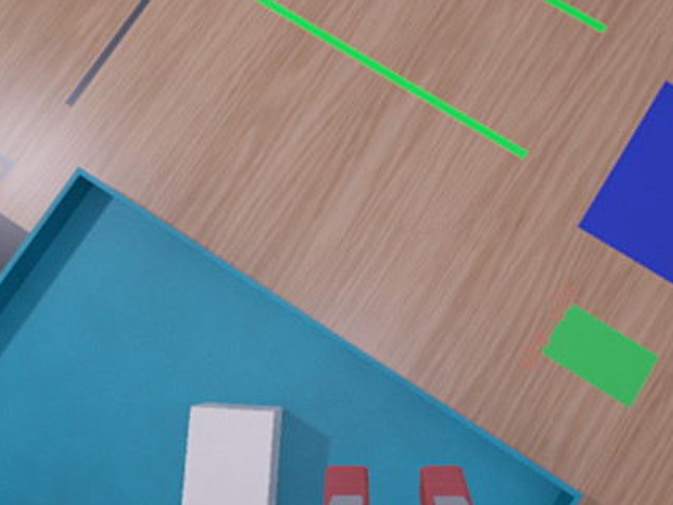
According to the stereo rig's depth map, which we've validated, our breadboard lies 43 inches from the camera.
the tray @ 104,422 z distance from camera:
10 inches
